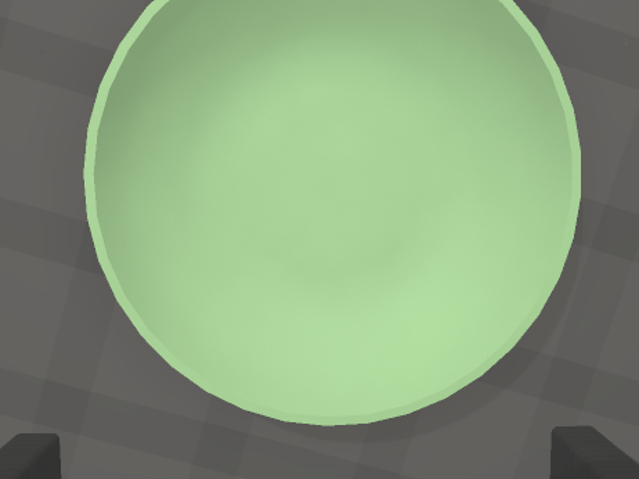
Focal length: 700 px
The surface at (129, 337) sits 25 cm from the camera.
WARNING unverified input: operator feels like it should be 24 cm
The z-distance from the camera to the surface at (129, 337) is 25 cm.
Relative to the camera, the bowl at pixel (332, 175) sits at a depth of 25 cm.
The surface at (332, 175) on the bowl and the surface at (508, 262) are 7 cm apart.
